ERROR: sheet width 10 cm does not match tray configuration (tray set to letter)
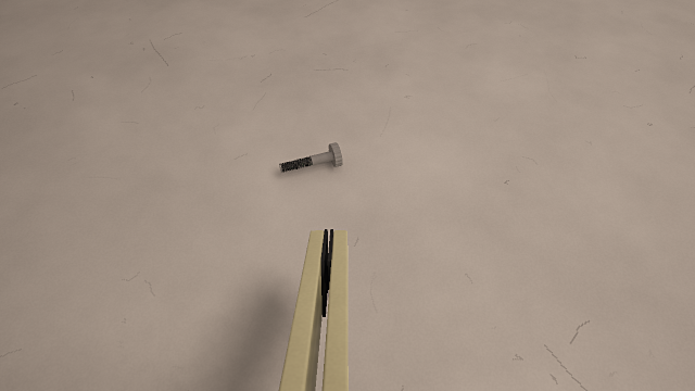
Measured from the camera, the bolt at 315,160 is 20 cm away.
